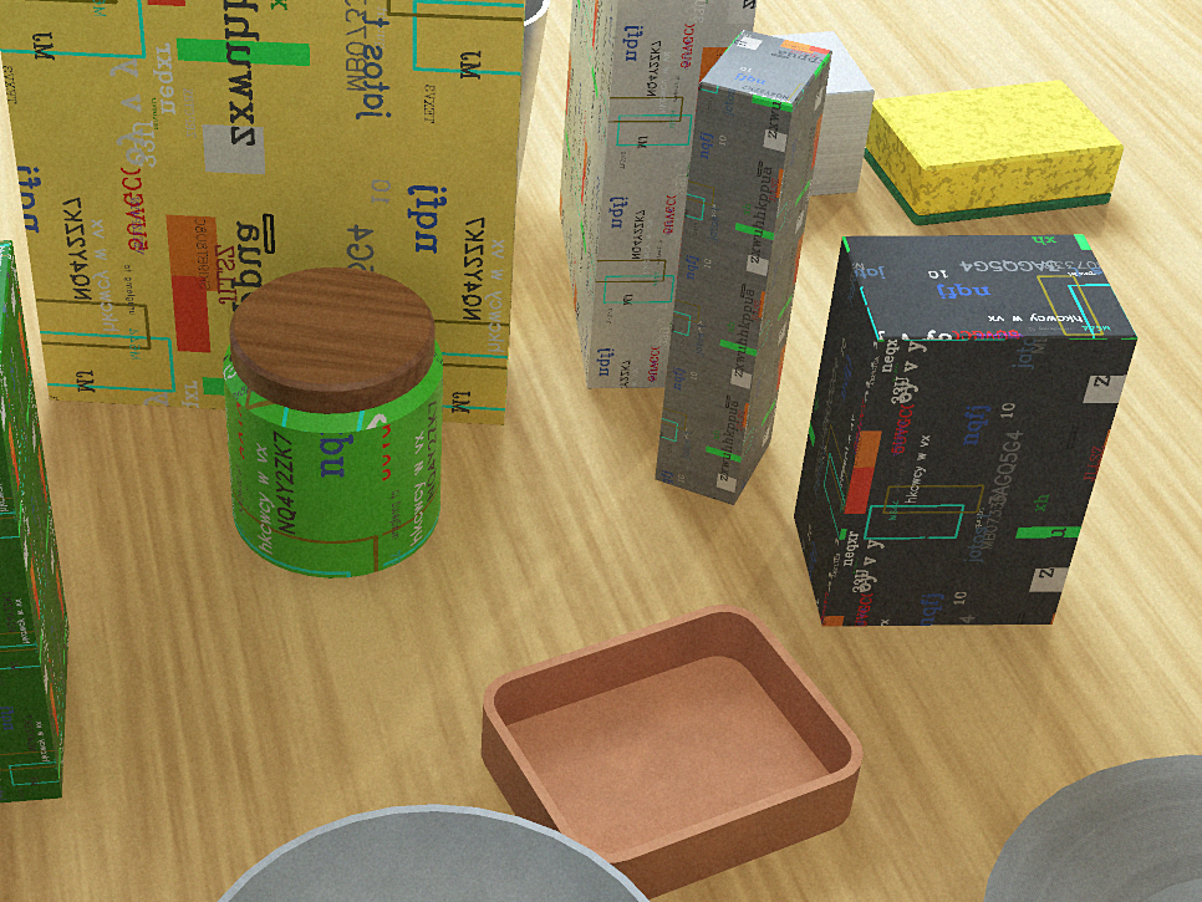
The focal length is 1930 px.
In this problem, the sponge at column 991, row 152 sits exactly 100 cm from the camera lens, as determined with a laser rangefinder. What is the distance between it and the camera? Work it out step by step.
Distance = 100.0 cm (from the question)
Answer: 100.0 cm
